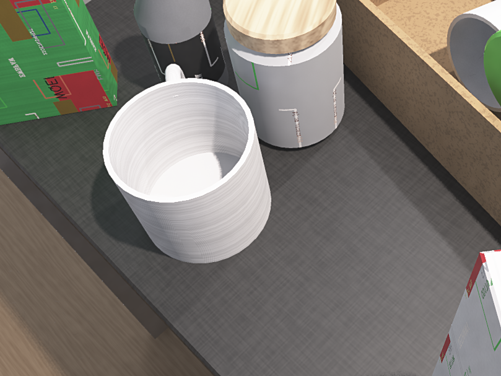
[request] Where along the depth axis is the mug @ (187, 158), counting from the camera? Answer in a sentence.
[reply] The mug @ (187, 158) sits 43 centimeters from the camera.
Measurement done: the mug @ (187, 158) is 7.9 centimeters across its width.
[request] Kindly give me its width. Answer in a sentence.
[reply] Edge to edge, the mug @ (187, 158) spans 7.9 centimeters.
